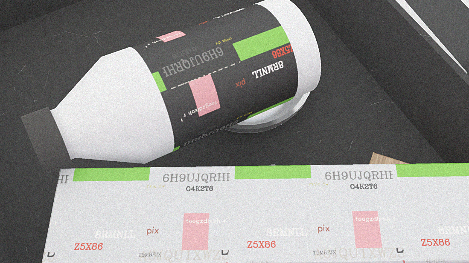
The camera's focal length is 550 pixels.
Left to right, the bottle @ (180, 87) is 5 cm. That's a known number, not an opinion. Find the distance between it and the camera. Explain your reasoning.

True size: about 5.0 cm, as given
Opposite edges: (151, 39), (195, 141)
Apparent size = sqrt((195 - 151)^2 + (141 - 39)^2) = 111 px
Distance = focal length * true size / apparent size = 550 * 5.0 / 111 = 24.8 cm
